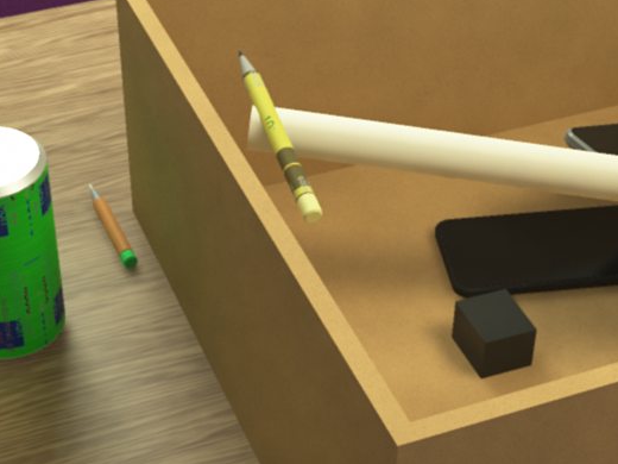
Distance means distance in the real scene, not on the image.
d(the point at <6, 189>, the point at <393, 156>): 20.9 cm
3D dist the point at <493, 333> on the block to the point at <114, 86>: 38.8 cm
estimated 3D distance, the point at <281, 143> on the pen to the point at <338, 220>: 17.2 cm
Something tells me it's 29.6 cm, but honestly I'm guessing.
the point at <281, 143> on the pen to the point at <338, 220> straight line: 17.2 cm
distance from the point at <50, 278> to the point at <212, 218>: 12.2 cm
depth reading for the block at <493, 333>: 85.3 cm
